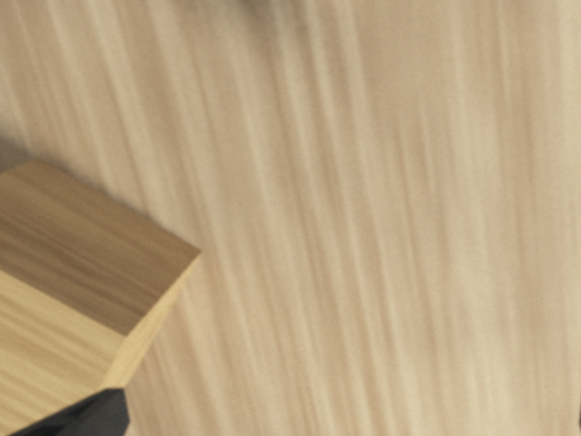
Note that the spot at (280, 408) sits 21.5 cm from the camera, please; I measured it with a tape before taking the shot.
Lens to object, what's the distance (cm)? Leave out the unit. 21.5
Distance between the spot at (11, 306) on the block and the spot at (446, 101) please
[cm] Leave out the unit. 11.2
